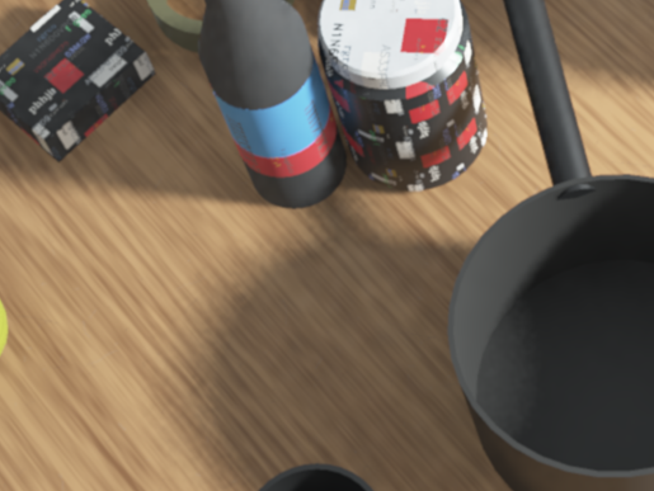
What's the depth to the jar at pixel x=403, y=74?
100.7 cm

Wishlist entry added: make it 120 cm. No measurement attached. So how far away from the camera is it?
100.7 cm

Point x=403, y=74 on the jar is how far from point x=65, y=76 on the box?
26 cm

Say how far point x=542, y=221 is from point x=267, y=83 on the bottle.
16.7 cm

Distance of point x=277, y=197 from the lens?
111.9 cm

